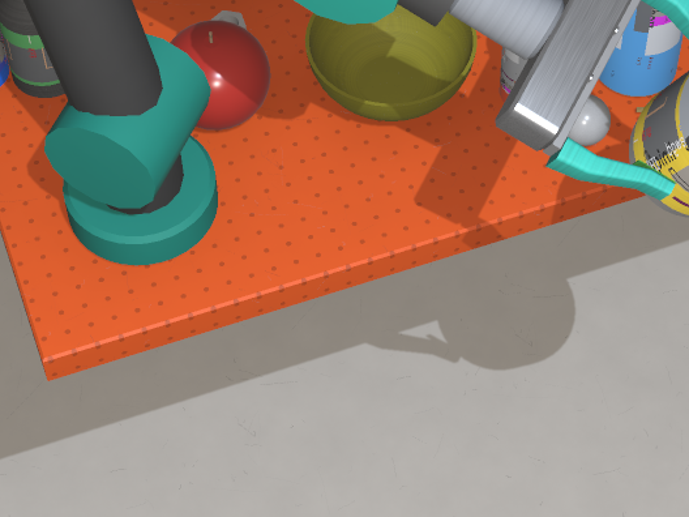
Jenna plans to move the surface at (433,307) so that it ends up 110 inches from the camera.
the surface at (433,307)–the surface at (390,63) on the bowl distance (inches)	33
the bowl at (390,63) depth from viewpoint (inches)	61
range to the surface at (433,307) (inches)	93
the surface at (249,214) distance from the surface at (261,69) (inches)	4
